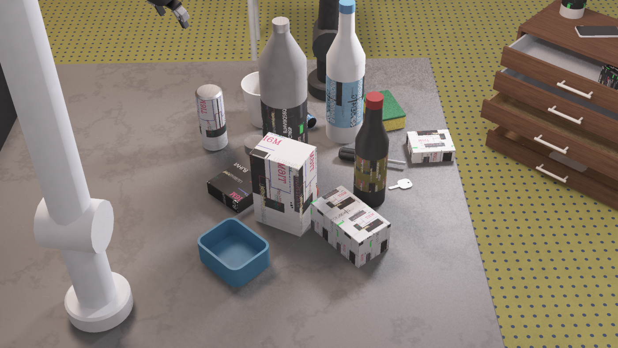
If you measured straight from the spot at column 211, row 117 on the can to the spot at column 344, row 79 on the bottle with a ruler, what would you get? about 0.27 meters
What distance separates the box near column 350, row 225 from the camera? about 1.22 meters
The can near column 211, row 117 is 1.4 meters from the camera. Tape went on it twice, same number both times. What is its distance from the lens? 1.4 meters
